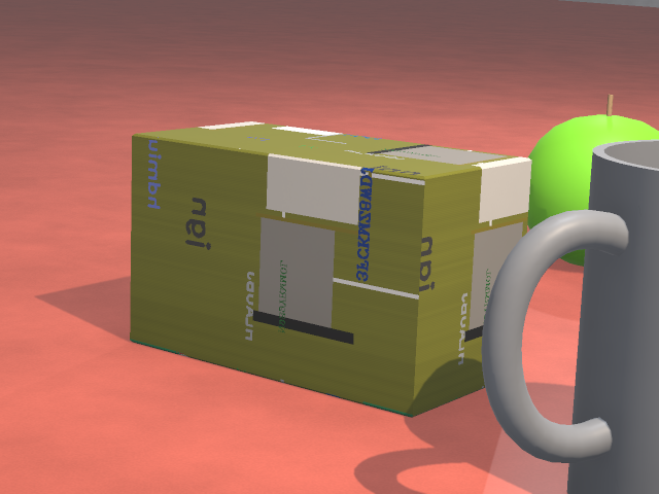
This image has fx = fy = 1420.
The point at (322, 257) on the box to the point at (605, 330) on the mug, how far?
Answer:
12.6 centimetres
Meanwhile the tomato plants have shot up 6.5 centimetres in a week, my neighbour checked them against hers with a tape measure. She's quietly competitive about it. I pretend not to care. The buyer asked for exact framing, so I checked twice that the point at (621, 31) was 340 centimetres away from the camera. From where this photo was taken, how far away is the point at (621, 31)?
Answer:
340 centimetres
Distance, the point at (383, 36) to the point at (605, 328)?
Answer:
243.6 centimetres
